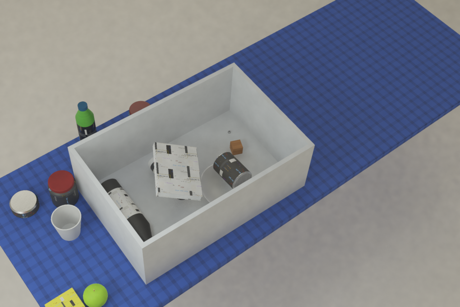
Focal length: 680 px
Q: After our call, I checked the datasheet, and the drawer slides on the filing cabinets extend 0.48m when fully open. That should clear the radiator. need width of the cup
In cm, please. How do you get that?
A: Depth ≈ 202.6 cm
Opposite edges: (51, 222), (80, 222)
Span in the image = 80 - 51 = 29 px
True span = depth · span in the image / focal length = 202.6 · 29 / 680 = 8.6 cm
